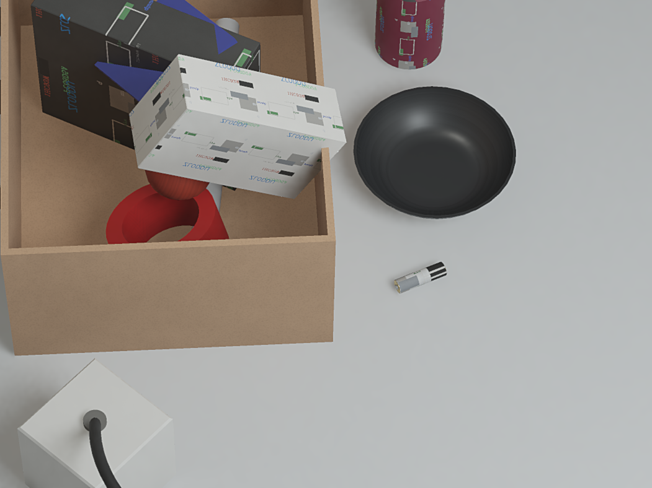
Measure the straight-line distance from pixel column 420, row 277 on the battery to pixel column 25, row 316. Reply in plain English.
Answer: The Euclidean distance from pixel column 420, row 277 on the battery to pixel column 25, row 316 measures 0.38 m.
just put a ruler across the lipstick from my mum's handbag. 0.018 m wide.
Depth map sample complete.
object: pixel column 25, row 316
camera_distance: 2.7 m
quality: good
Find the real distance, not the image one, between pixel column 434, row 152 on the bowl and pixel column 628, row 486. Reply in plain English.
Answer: Measured in 3D, the distance from pixel column 434, row 152 on the bowl to pixel column 628, row 486 is 0.41 m.
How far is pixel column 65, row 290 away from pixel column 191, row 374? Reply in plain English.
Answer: Measured in 3D, the distance from pixel column 65, row 290 to pixel column 191, row 374 is 0.16 m.
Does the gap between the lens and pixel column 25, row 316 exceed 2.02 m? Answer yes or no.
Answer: yes
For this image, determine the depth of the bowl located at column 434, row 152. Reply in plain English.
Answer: The distance from the camera to the bowl located at column 434, row 152 is 2.89 m.
